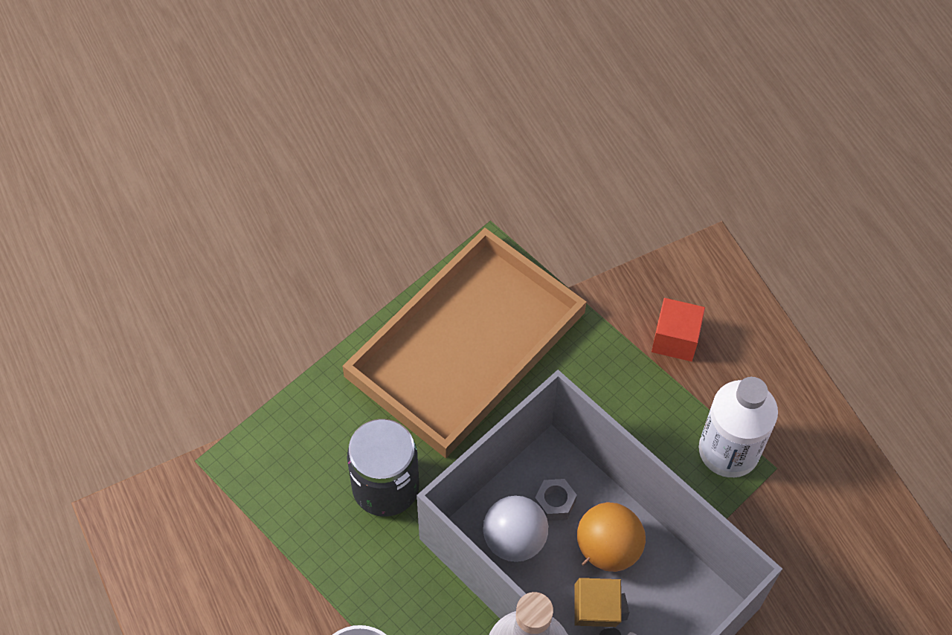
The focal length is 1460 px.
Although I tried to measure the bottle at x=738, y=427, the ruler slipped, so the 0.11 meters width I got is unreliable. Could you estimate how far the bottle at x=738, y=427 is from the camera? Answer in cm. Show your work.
Physical span ≈ 6.5 cm
Endpoints: (708, 415), (768, 437)
Span in pixels = √((768 - 708)² + (437 - 415)²) = 64 px
Distance from the camera = focal length · physical span / span in pixels = 1460 · 6.5 / 64 = 148.3 cm
